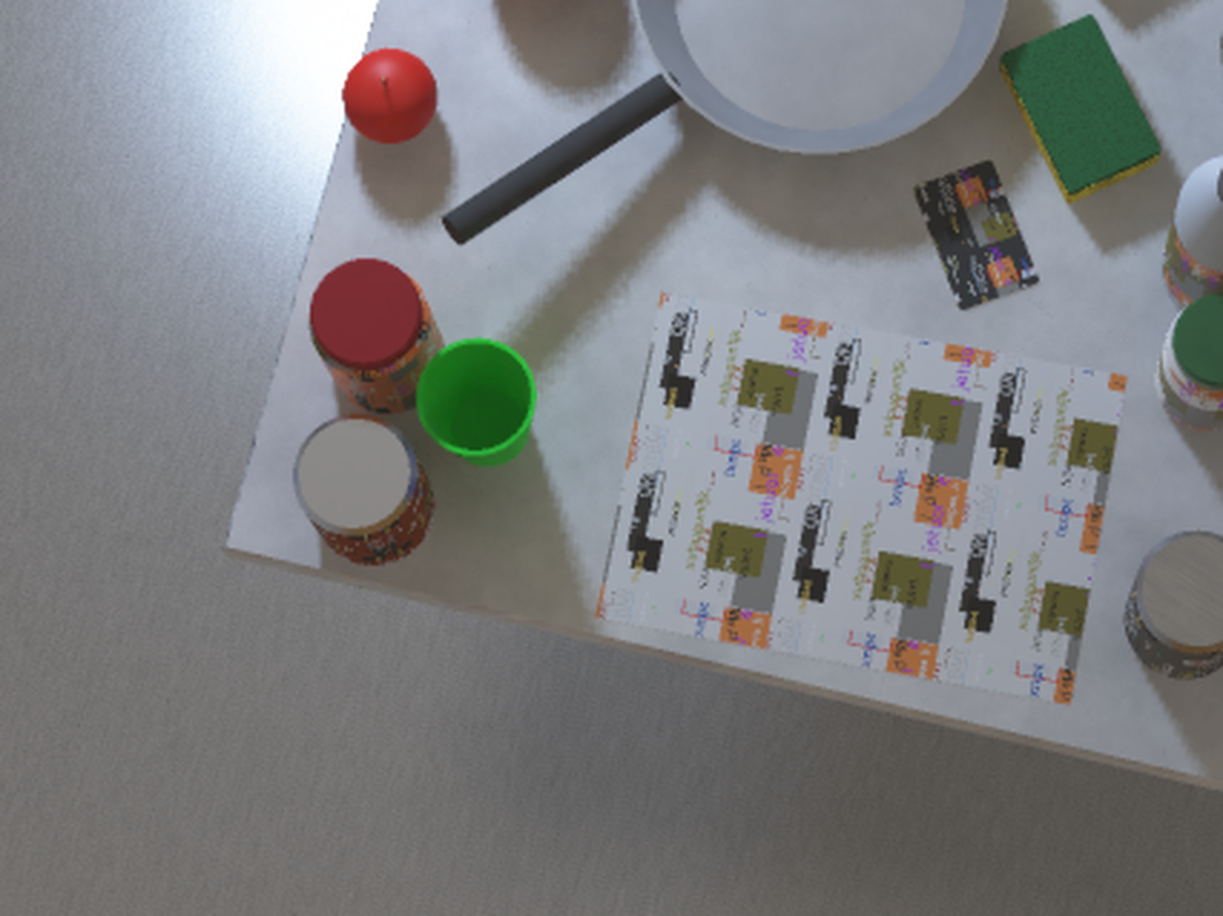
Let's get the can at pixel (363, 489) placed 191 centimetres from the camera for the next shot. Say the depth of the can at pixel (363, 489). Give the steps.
True size ≈ 7.1 cm
Endpoints: (315, 523), (415, 456)
Apparent size = √((415 − 315)² + (523 − 456)²) = 120 px
Focal length ≈ 4170 px
Depth = focal length × true size ÷ apparent size = 4170 × 7.1 ÷ 120 = 246.7 cm
